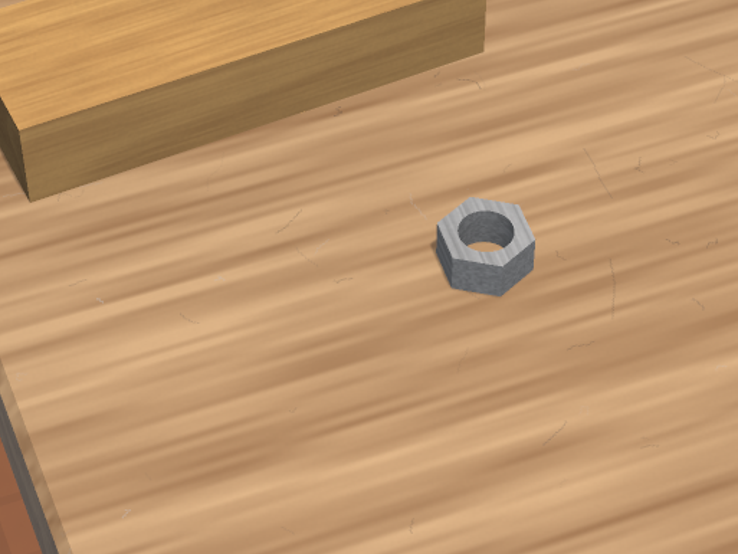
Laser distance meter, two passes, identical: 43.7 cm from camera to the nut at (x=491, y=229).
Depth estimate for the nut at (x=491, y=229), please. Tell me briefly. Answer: In camera coordinates, the nut at (x=491, y=229) has a depth of 43.7 cm.
